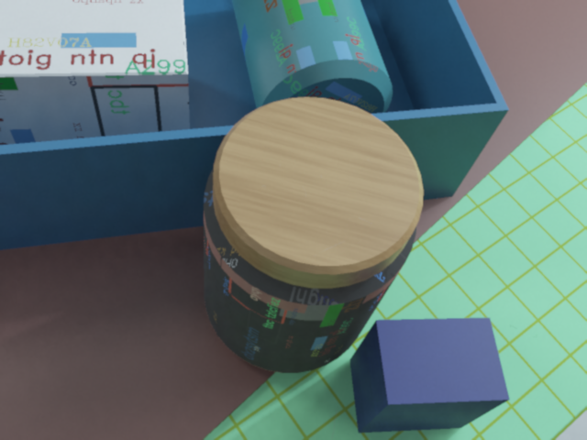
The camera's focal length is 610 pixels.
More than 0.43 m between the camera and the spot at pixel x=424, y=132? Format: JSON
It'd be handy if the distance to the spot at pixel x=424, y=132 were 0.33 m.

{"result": false}

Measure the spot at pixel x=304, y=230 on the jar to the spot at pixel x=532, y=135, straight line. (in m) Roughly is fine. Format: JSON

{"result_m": 0.24}

